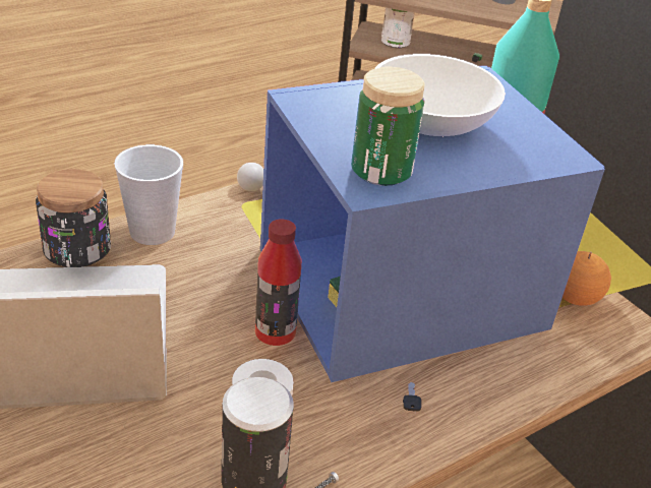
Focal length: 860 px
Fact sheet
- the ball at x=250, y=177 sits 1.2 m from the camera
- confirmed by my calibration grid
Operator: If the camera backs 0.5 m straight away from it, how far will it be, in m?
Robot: 1.7 m
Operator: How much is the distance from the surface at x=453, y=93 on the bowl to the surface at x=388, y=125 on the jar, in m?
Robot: 0.22 m
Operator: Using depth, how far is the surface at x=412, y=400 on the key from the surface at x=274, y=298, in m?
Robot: 0.19 m
